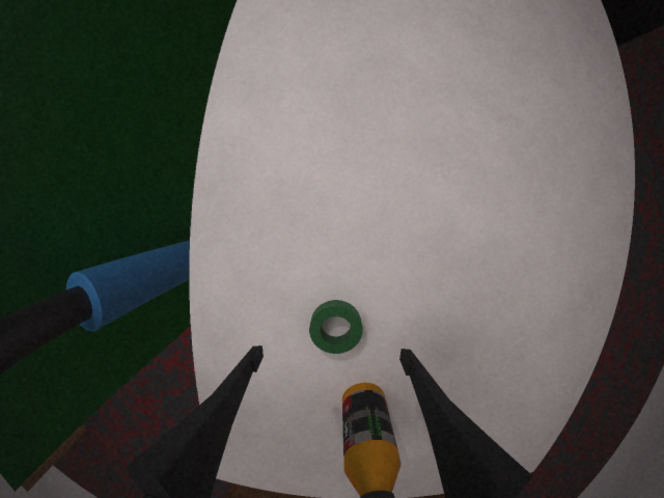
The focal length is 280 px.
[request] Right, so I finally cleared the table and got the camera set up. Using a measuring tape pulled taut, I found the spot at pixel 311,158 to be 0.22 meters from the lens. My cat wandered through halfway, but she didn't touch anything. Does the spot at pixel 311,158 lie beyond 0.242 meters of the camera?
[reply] Nope
